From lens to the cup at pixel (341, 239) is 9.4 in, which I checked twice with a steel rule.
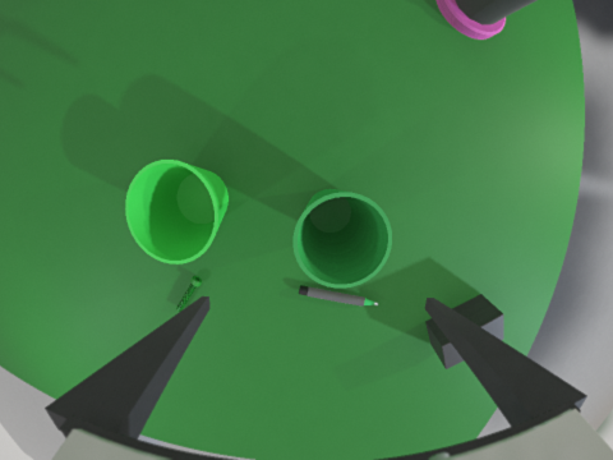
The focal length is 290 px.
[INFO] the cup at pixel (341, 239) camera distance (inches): 9.4
